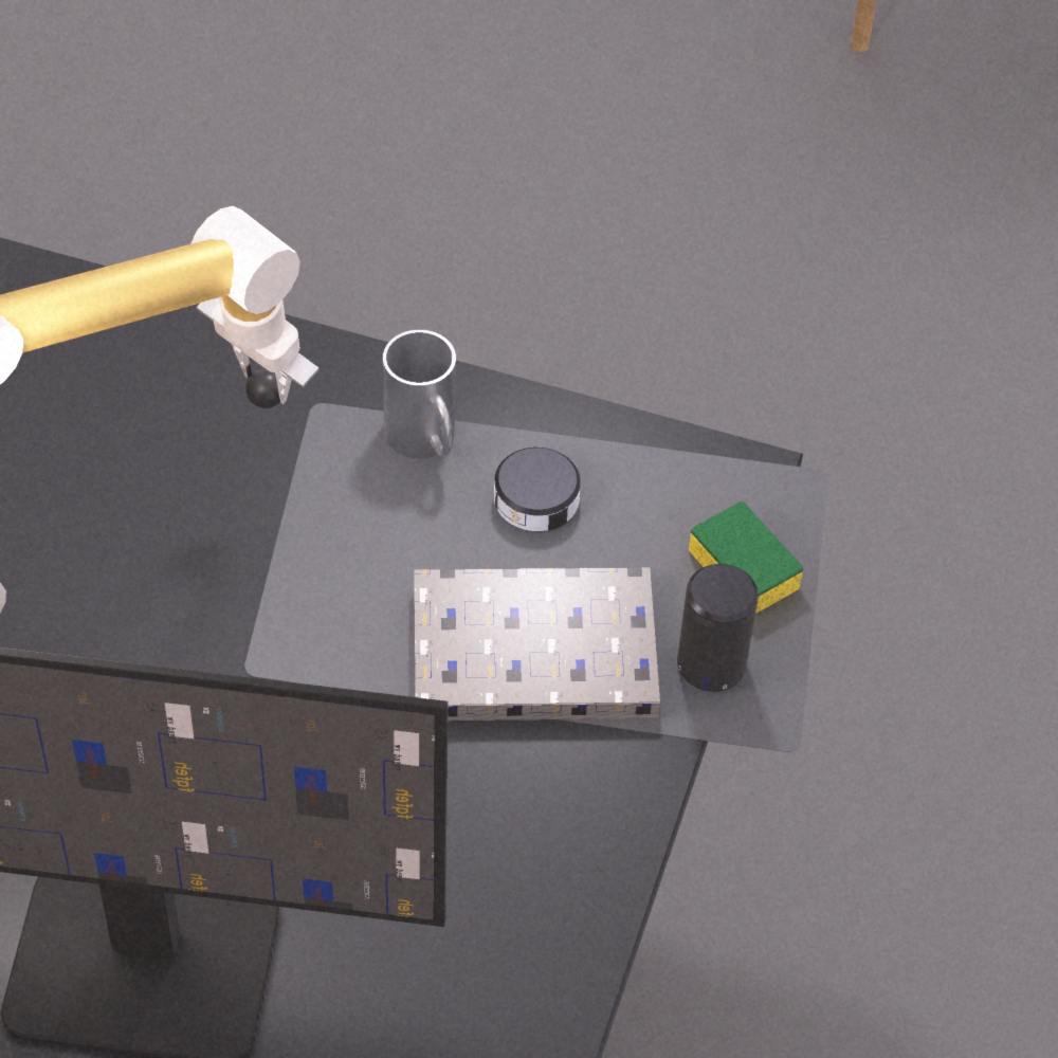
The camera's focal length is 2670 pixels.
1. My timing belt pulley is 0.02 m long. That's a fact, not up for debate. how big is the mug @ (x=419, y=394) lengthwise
approx. 0.13 m
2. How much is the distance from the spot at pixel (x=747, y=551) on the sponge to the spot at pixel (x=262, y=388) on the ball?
approx. 0.49 m
